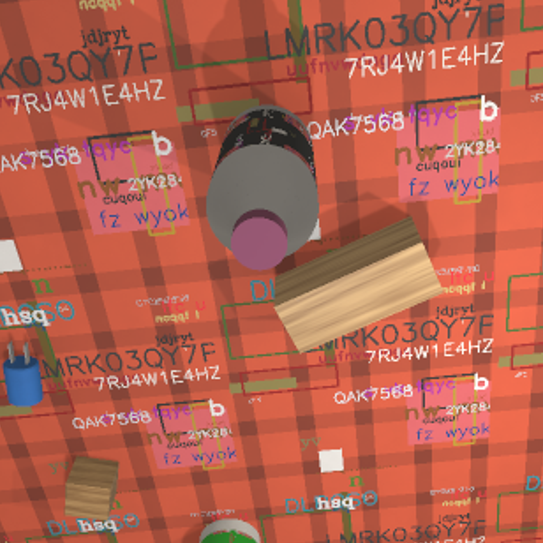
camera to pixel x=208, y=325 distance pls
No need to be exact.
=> Approximately 61 cm.
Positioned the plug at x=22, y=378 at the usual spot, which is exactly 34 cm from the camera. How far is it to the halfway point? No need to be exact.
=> 17 cm.
